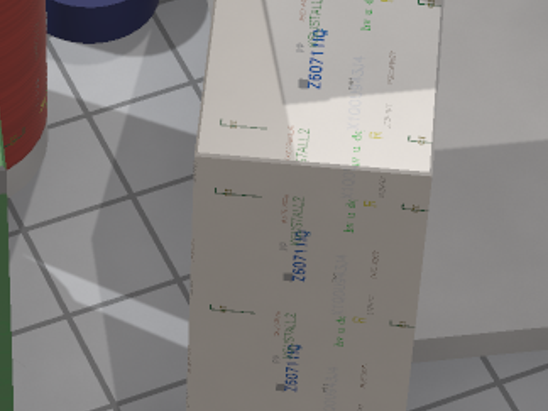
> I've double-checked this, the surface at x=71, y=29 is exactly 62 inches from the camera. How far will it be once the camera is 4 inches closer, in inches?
58 inches
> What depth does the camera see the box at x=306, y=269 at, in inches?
approximately 49.3 inches
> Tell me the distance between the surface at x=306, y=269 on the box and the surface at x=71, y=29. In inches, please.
approximately 13.9 inches
